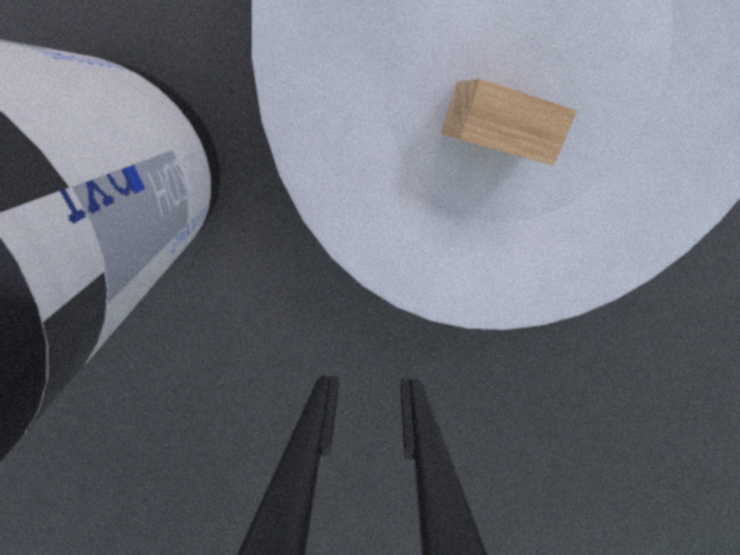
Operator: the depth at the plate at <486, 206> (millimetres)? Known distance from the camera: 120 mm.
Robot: 120 mm
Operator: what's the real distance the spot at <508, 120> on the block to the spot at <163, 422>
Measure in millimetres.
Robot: 152 mm
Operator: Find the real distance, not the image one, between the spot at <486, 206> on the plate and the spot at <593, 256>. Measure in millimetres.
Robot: 39 mm
